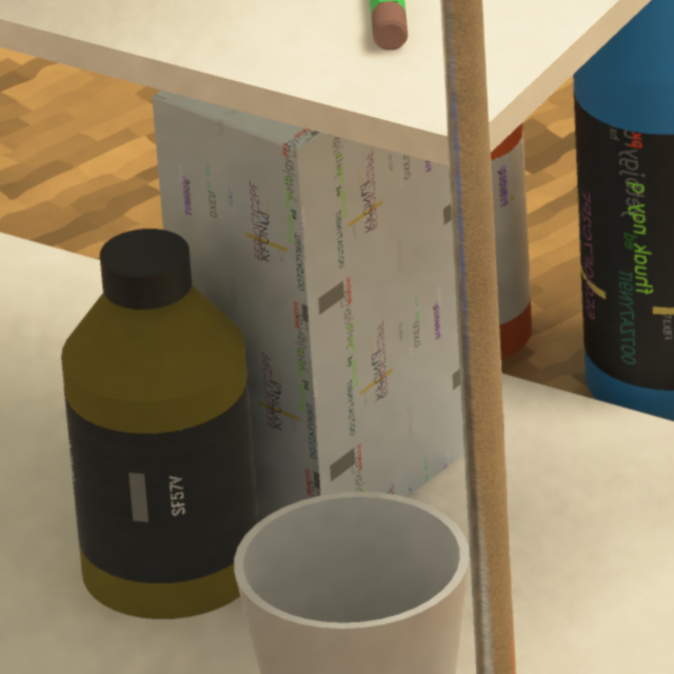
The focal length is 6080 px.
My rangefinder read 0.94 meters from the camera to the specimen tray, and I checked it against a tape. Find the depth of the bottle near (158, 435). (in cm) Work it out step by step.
Real size ≈ 6.1 cm
Endpoints: (68, 431), (249, 416)
Size in the image = √((249 − 68)² + (431 − 416)²) = 182 px
Distance = focal length × real size / size in the image = 6080 × 6.1 / 182 = 203.8 cm
